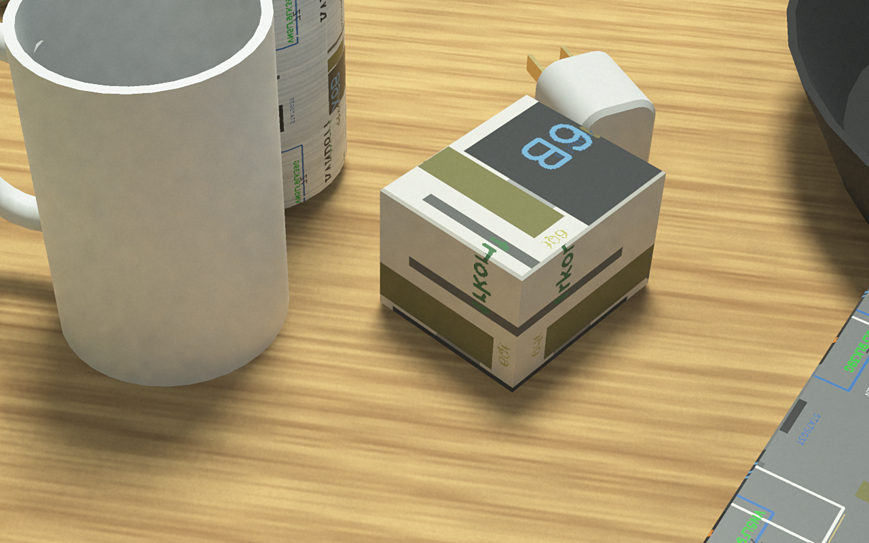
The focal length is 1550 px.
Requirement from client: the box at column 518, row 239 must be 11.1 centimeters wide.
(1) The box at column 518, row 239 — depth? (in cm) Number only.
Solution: 42.7
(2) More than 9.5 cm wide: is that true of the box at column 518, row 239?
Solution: no
